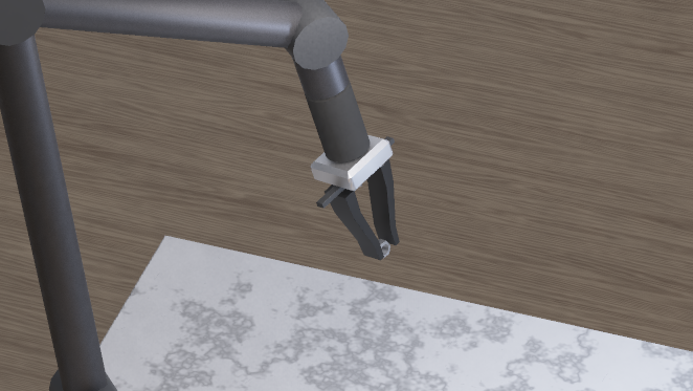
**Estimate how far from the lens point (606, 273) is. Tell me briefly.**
Roughly 4.57 m.

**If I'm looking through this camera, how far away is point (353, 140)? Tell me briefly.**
Approximately 3.05 m.

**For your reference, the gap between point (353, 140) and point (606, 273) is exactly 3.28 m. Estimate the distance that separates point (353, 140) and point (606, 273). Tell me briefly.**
According to the information above, 3.28 m.

